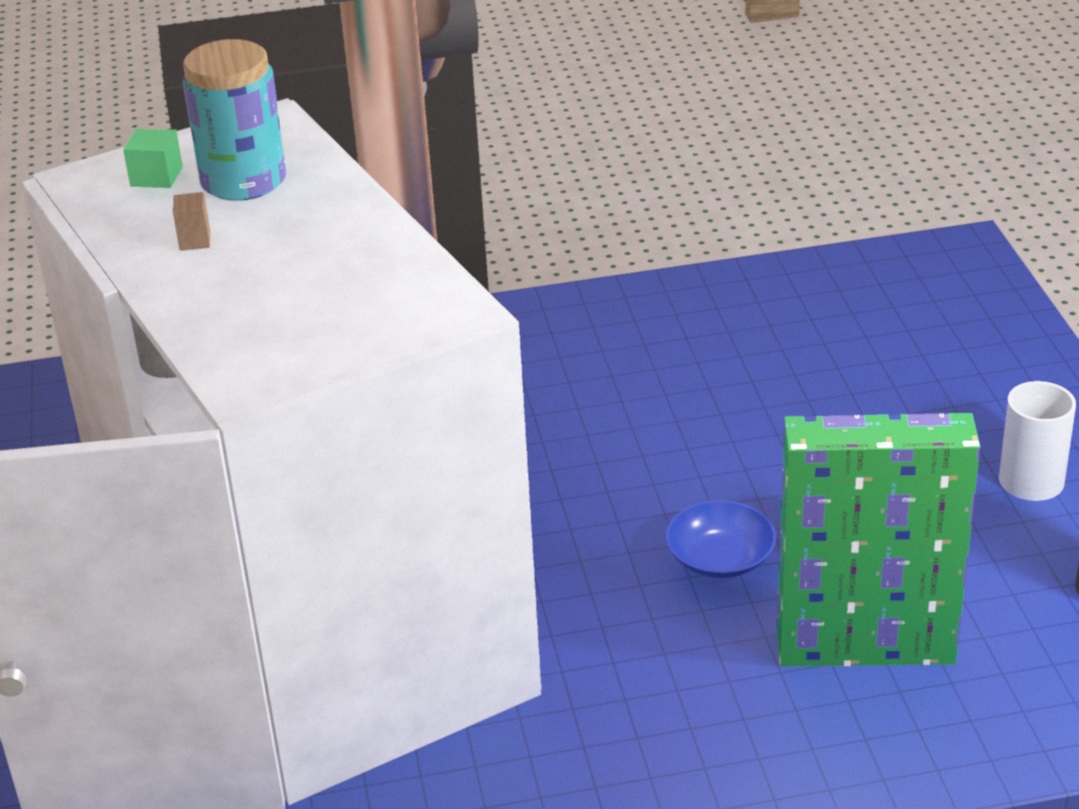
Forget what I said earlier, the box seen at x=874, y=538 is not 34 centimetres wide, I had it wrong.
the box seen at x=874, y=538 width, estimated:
18 centimetres.
